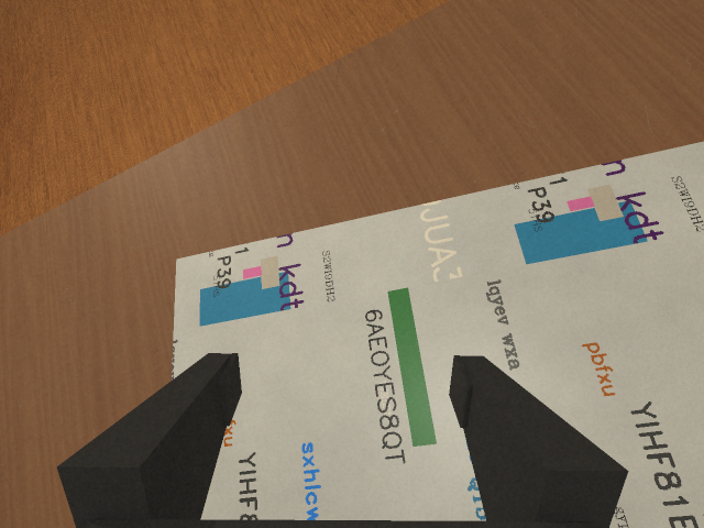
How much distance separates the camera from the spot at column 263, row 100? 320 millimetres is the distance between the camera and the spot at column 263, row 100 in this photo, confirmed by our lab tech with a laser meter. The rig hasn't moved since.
320 millimetres
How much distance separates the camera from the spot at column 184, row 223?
Around 297 millimetres
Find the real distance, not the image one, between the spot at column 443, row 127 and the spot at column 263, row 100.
Around 143 millimetres
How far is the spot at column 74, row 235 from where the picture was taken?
Around 318 millimetres
